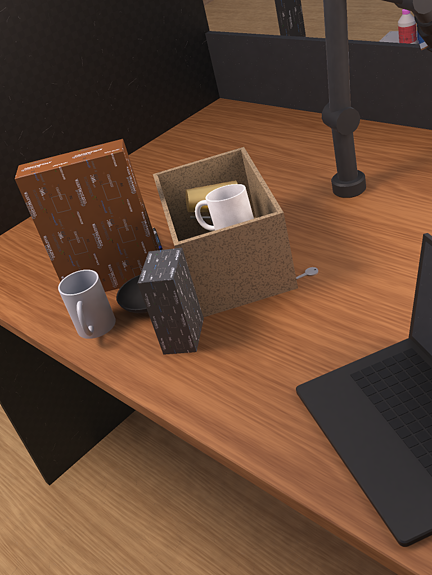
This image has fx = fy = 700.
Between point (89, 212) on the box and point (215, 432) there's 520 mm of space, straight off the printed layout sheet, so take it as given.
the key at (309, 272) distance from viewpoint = 1357 mm
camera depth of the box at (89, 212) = 1353 mm
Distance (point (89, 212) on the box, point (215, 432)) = 520 mm
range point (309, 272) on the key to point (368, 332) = 213 mm
